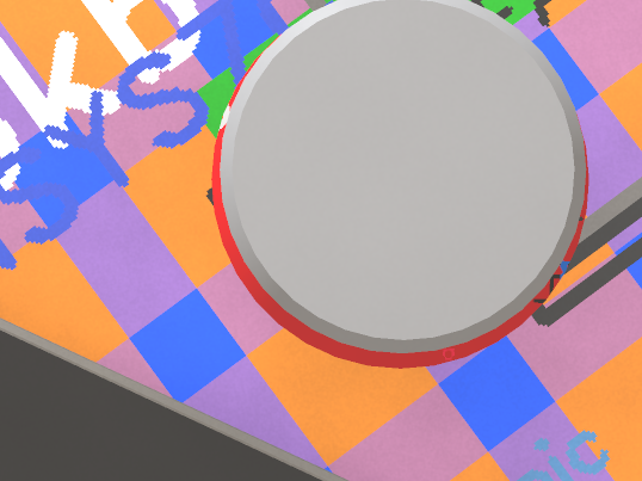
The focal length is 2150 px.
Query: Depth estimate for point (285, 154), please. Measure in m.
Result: 0.327m
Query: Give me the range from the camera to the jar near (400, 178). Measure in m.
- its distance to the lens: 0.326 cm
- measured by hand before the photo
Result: I think there's been a mix-up: it looks like 0.326m, not 0.326 cm.
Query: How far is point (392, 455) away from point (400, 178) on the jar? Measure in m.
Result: 0.148m
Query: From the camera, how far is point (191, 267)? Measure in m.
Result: 0.466m
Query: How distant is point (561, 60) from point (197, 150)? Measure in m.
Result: 0.082m
